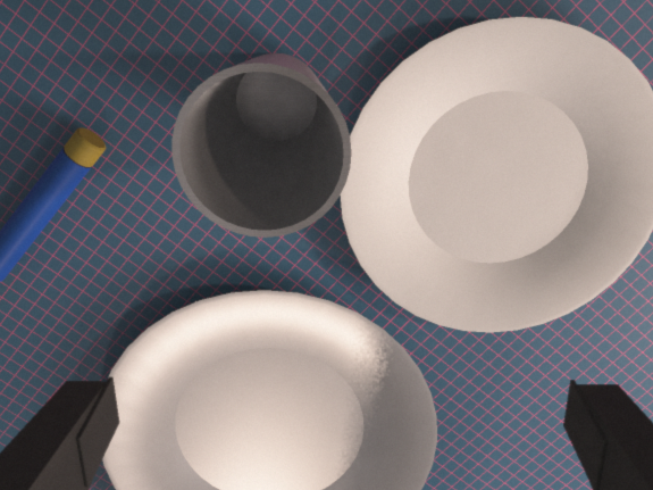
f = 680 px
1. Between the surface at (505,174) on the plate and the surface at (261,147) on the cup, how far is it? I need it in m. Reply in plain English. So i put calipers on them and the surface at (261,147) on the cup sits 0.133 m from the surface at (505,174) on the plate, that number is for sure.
Straight line: 0.133 m.
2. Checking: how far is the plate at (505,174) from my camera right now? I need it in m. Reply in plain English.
That's 0.369 m.
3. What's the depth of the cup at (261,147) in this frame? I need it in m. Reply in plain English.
Depth: 0.348 m.
